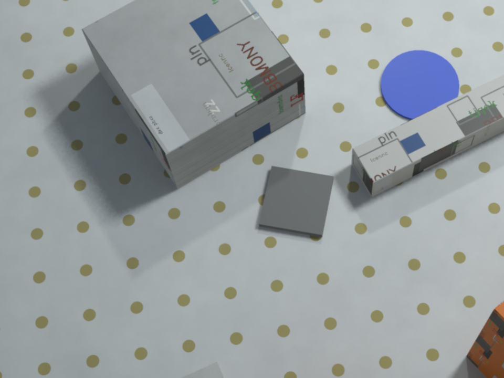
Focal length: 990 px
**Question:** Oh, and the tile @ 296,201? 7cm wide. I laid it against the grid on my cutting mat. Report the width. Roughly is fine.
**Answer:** 7cm

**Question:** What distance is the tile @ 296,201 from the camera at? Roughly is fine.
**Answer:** It's 109cm away.

